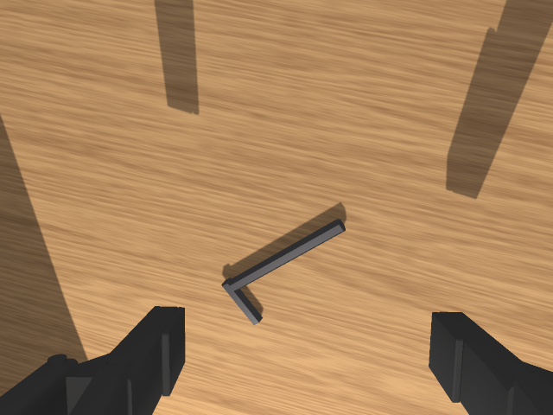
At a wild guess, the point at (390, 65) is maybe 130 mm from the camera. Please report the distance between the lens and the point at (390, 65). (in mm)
166 mm
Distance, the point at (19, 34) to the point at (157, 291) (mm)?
128 mm
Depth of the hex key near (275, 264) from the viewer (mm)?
200 mm
